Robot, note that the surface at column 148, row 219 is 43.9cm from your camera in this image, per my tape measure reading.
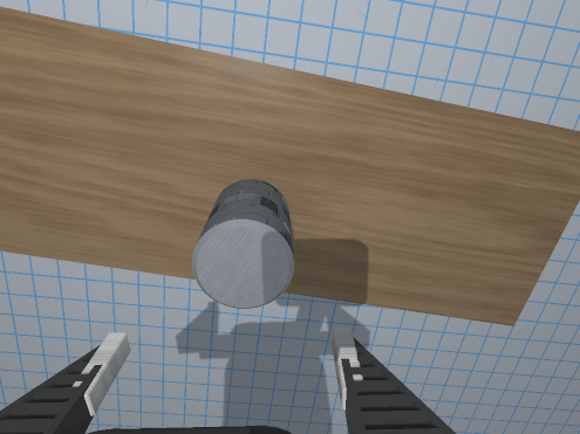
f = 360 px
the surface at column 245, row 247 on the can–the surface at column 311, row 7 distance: 25.4cm
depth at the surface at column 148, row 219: 43.9cm
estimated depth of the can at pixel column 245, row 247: 30.7cm
